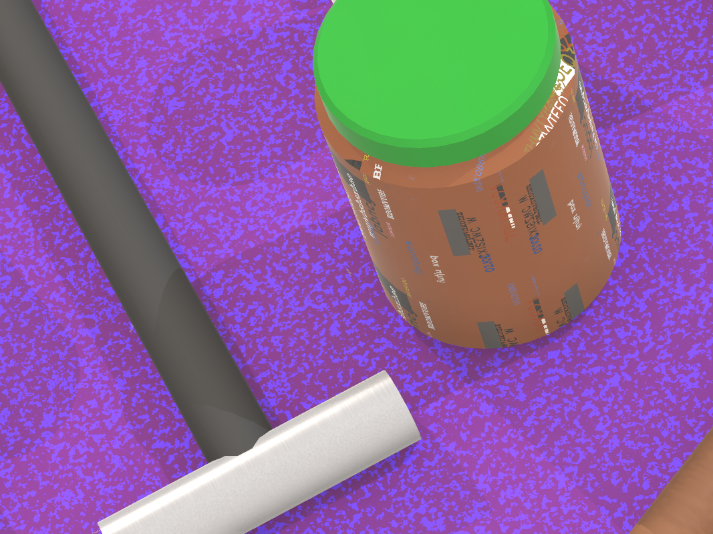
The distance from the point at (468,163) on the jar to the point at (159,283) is 15.3 cm.
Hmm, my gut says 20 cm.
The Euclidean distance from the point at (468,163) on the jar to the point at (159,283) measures 15.3 cm.
